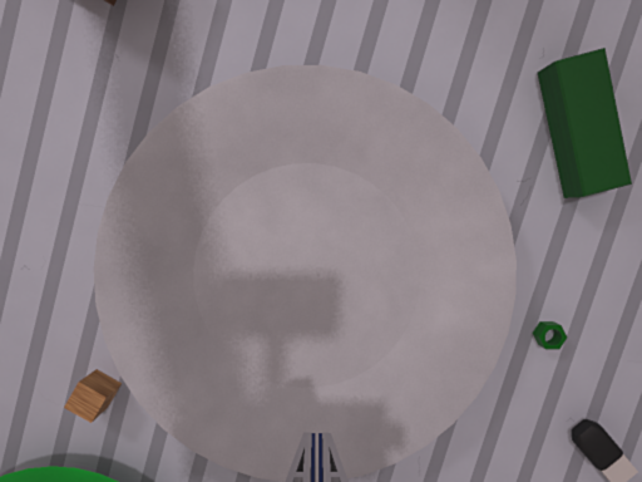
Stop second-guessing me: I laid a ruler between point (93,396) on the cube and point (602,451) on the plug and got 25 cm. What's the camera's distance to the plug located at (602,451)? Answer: 19.1 cm
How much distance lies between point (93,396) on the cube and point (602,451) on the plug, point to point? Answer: 25 cm
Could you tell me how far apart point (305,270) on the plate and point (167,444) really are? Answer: 11.6 cm
